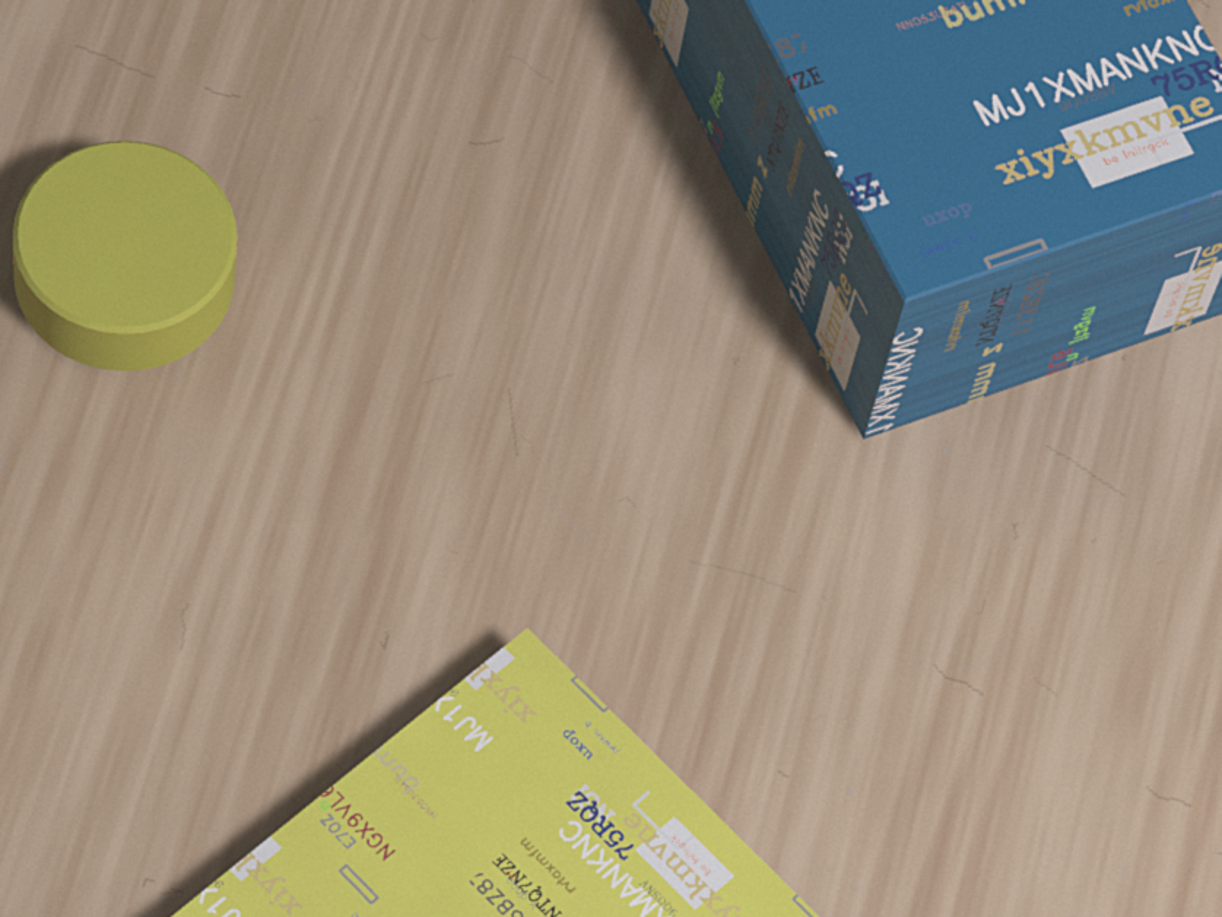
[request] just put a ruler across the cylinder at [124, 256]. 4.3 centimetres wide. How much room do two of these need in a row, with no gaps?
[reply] 8.6 centimetres
